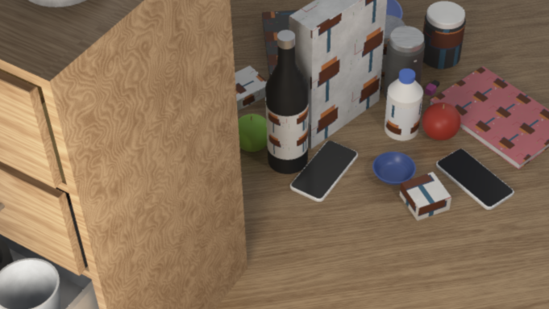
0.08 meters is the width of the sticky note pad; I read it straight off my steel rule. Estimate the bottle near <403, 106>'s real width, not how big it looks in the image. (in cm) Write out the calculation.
Depth ~ 181.4 cm
Edges: (386, 102), (420, 106)
Span in the image = sqrt((420 - 386)**2 + (106 - 102)**2) = 34 px
Focal length ~ 960 px
True span = depth * span in the image / focal length = 181.4 * 34 / 960 = 6.4 cm
